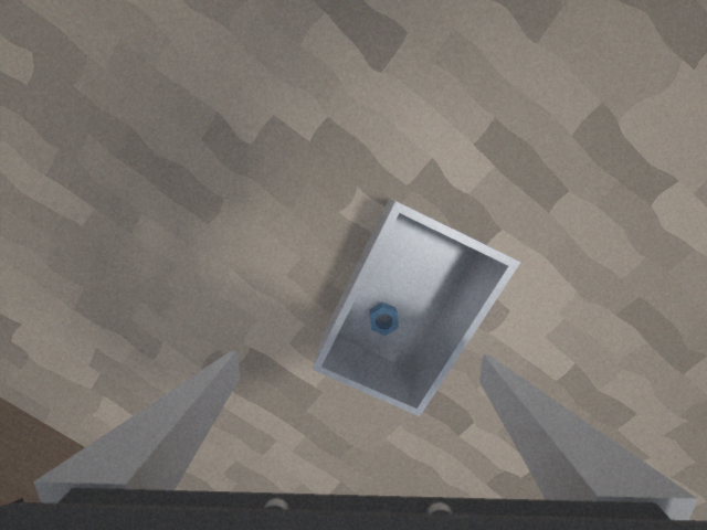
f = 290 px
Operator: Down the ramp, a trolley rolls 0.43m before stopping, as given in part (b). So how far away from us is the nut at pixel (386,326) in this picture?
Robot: 0.174m.
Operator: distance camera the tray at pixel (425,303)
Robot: 0.174m.
